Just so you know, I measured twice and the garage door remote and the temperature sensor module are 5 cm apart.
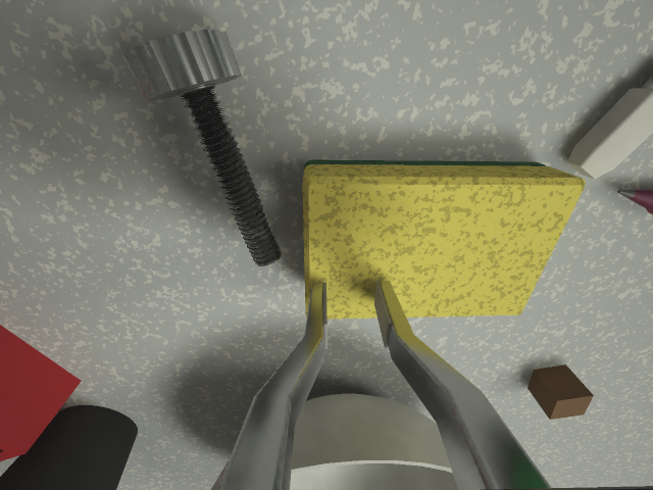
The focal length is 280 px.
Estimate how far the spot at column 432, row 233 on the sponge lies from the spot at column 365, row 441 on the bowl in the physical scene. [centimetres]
Approx. 10 cm.
